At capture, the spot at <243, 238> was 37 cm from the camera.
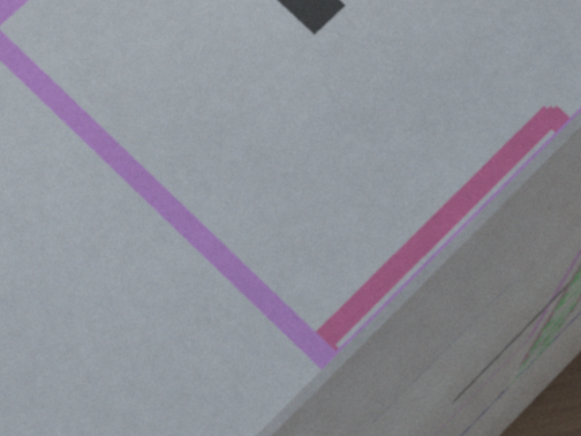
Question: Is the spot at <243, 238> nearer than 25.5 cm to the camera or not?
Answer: No

